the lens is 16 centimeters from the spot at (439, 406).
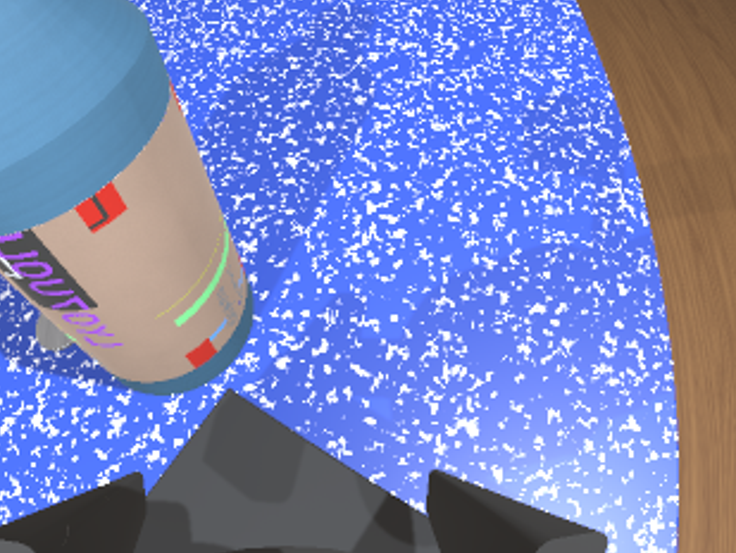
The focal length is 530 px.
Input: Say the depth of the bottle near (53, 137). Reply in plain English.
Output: The bottle near (53, 137) is at a depth of 7.3 centimeters.
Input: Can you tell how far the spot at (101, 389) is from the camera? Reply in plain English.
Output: The distance from the camera to the spot at (101, 389) is 16.2 centimeters.
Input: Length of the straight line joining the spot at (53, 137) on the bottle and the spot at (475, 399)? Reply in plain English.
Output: Measured in 3D, the distance from the spot at (53, 137) on the bottle to the spot at (475, 399) is 13.7 centimeters.
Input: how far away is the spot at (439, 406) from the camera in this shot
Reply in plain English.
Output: Measured from the camera, the spot at (439, 406) is 16 centimeters away.
